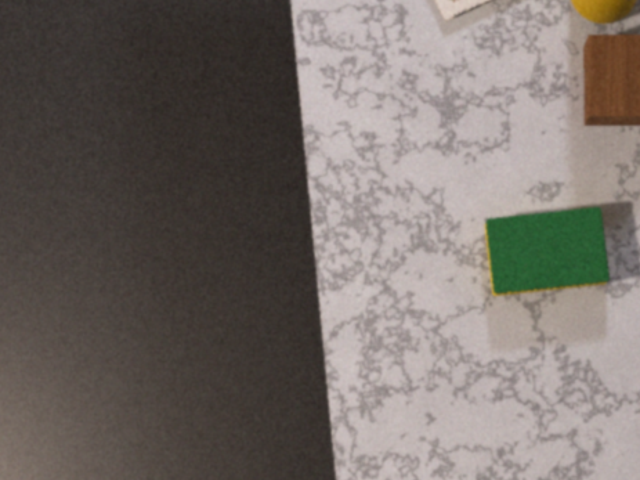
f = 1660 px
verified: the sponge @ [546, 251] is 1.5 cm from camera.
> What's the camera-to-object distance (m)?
1.5 cm can't be right. It looks like about 1.49 meters.
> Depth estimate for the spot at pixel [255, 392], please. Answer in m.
about 2.21 meters
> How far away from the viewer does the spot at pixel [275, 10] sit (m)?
about 2.27 meters
